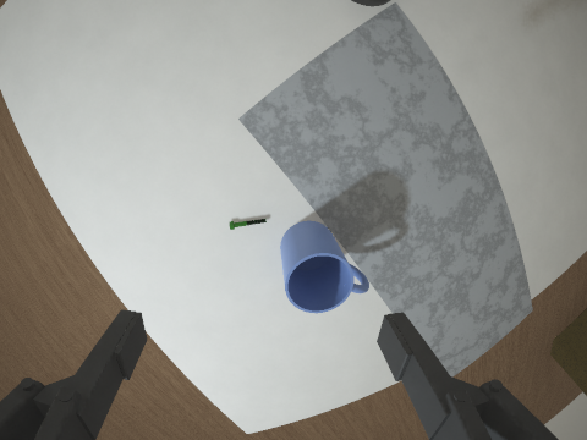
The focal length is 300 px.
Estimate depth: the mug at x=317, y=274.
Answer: approx. 15 inches
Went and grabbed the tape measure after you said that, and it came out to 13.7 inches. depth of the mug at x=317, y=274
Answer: 13.7 inches
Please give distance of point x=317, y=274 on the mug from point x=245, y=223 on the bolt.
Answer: approx. 4 inches
